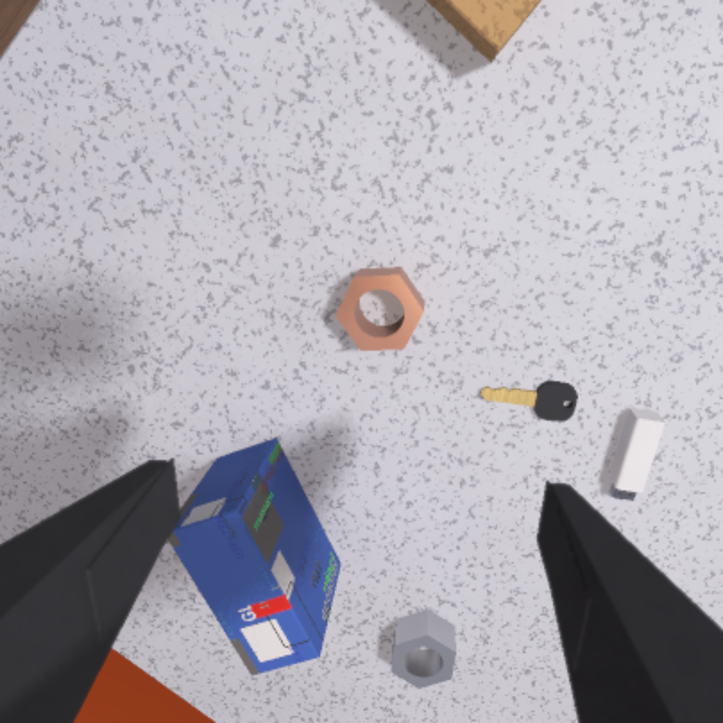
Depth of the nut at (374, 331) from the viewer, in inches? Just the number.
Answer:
9.2
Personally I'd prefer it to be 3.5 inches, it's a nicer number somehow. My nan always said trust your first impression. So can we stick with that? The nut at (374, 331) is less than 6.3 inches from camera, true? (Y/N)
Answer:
N
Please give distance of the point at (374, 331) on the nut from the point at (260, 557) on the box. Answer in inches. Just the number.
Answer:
4
